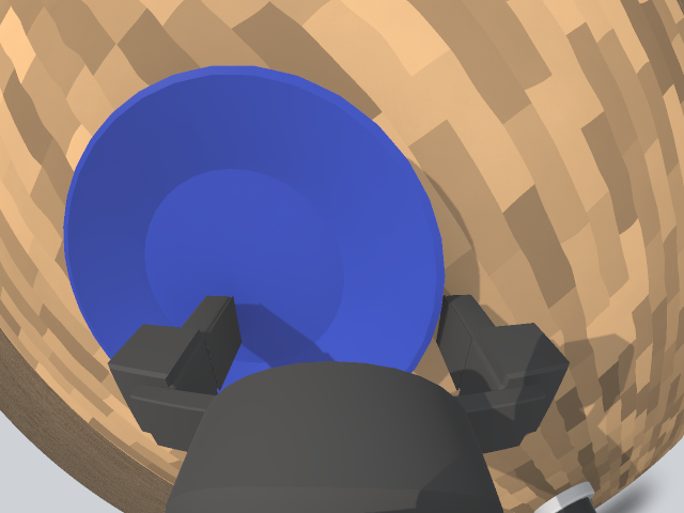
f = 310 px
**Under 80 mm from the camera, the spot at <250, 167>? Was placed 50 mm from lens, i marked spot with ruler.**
yes

